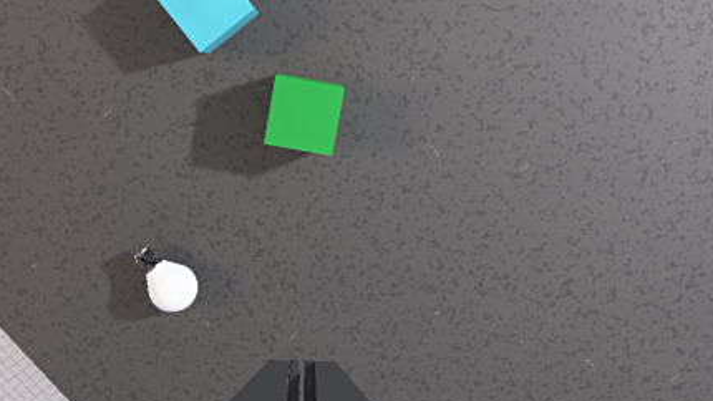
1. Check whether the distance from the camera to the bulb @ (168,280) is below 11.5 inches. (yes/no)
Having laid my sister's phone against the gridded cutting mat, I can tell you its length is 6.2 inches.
No
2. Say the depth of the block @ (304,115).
14.9 inches
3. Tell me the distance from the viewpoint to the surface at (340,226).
17.3 inches
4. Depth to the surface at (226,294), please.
17.5 inches
